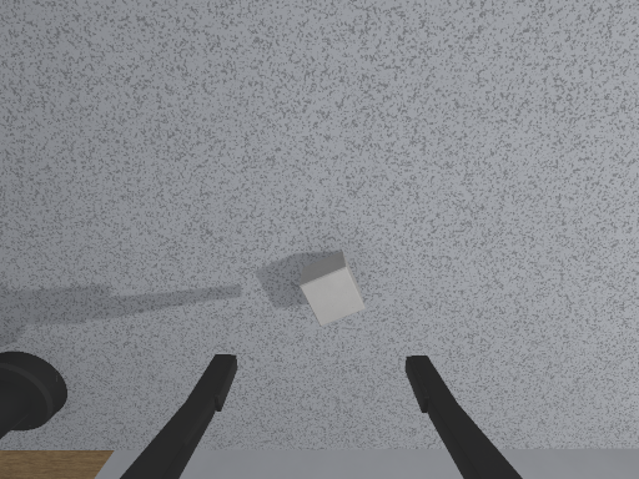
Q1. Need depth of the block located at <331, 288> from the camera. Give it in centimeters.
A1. Around 21.8cm.

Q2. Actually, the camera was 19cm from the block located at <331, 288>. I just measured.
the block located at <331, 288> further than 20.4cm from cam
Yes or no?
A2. No.

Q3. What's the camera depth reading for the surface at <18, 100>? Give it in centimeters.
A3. Around 19.1cm.

